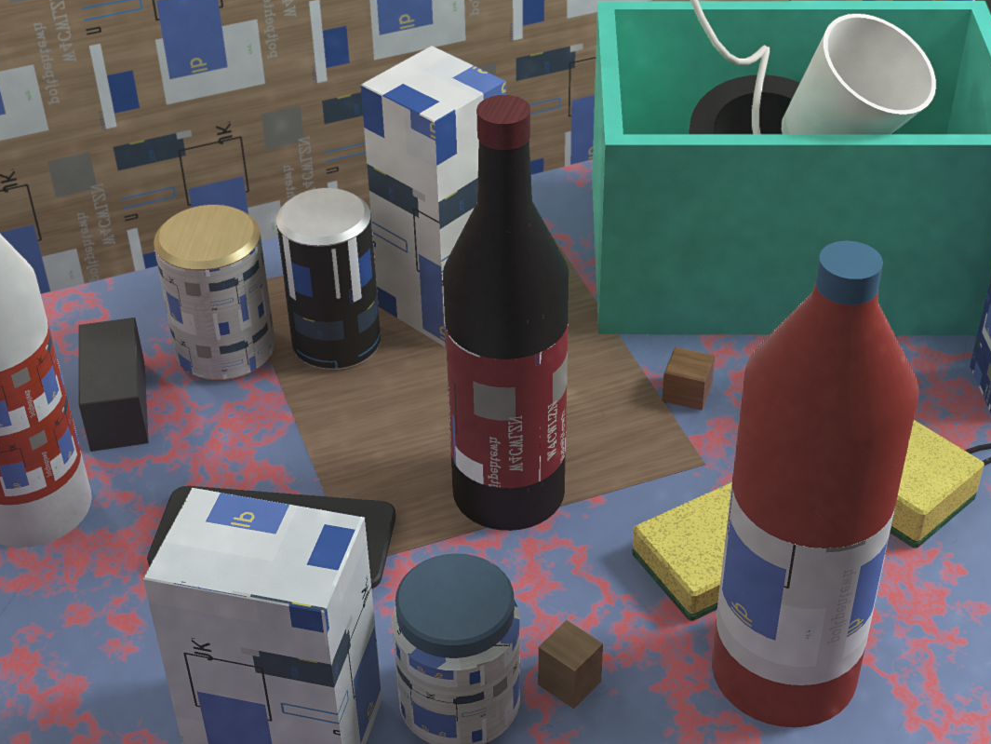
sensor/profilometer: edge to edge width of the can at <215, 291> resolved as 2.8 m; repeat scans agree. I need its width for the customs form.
About 2.8 in, going by the photo. Is 2.8 m a typo?
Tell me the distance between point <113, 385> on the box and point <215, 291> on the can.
3.7 in.
